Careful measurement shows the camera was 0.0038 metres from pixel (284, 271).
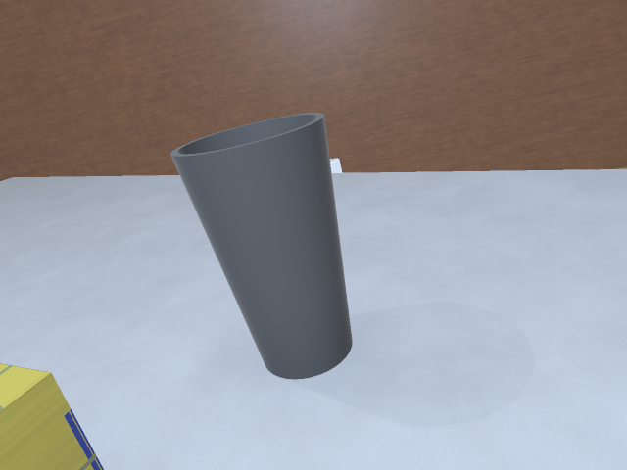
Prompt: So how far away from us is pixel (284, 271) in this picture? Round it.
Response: 0.0038 metres can't be right. It looks like about 0.18 metres.

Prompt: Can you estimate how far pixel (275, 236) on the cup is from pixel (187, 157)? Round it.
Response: Approximately 0.04 metres.

